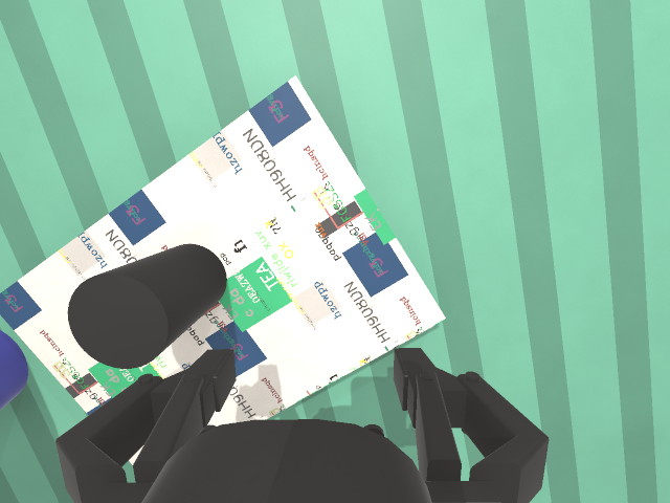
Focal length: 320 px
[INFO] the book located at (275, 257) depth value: 0.18 meters.
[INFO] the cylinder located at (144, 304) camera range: 0.12 meters.
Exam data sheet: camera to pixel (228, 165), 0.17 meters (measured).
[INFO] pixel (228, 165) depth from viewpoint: 0.17 meters.
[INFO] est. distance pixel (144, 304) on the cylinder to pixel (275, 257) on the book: 0.07 meters.
